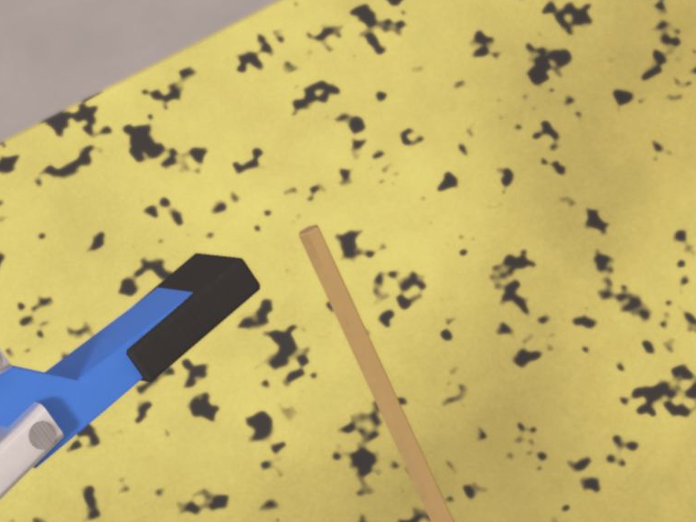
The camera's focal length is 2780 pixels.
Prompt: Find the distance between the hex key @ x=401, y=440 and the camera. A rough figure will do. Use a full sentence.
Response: The range from the camera to the hex key @ x=401, y=440 is 0.48 m.

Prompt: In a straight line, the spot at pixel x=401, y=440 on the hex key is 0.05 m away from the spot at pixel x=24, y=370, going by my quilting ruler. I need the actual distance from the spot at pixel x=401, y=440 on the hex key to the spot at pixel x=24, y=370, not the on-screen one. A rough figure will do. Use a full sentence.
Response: Measured in 3D, the distance from the spot at pixel x=401, y=440 on the hex key to the spot at pixel x=24, y=370 is 0.05 m.

